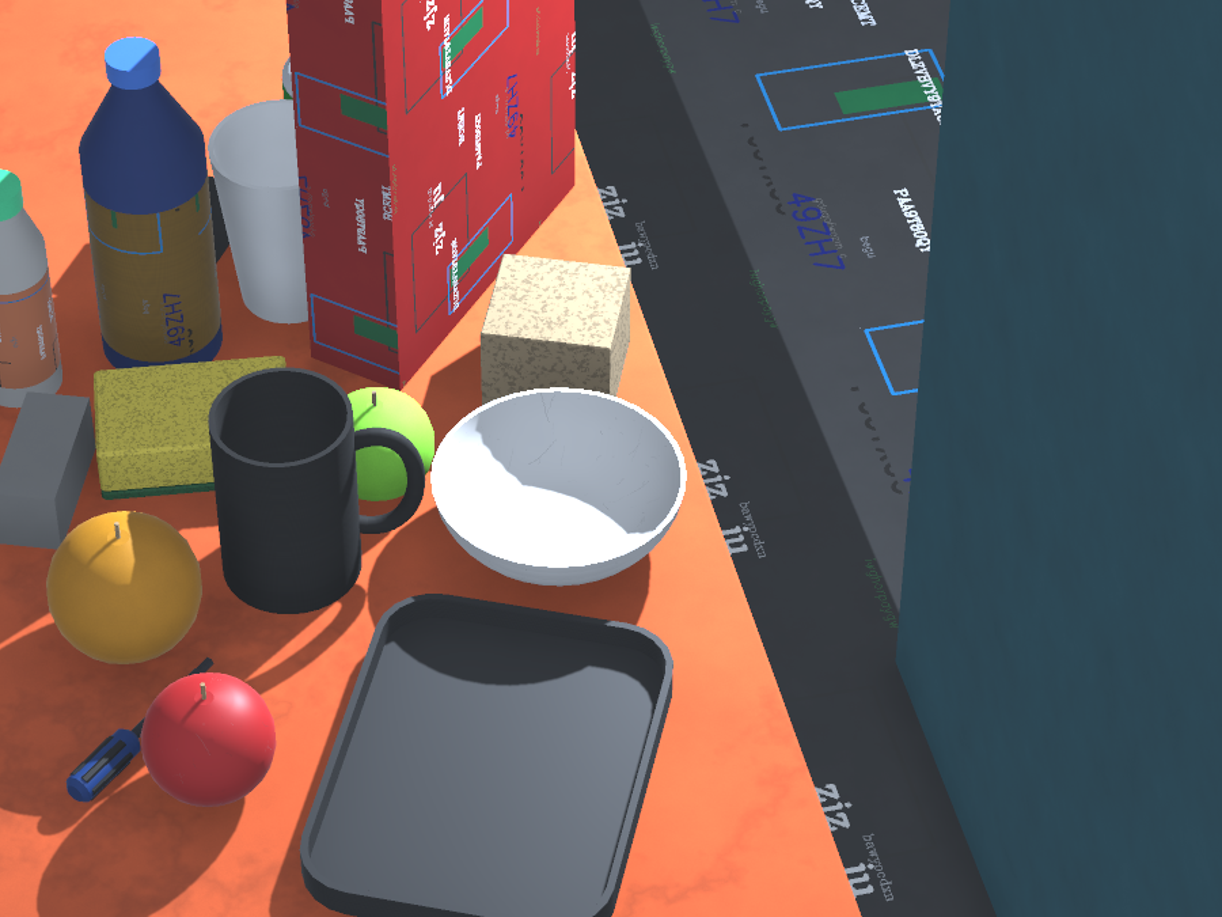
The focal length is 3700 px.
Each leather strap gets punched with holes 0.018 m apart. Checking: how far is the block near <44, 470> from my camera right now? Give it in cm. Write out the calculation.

Real size ≈ 4.9 cm
Opposite edges: (2, 456), (83, 483)
Size in pixels = √((83 - 2)² + (483 - 456)²) = 85 px
Distance = focal length × real size / size in pixels = 3700 × 4.9 / 85 = 213.3 cm
